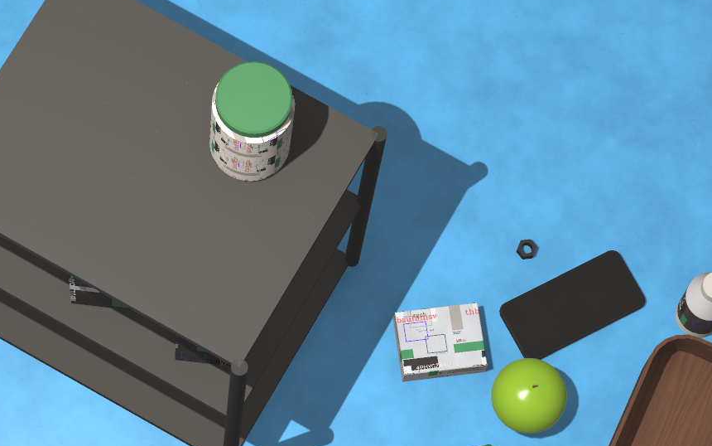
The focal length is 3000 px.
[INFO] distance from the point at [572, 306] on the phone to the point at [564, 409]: 13 cm
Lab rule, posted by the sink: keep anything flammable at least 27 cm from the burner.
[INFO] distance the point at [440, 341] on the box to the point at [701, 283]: 29 cm
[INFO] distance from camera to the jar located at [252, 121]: 275 cm
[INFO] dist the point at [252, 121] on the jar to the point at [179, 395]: 55 cm
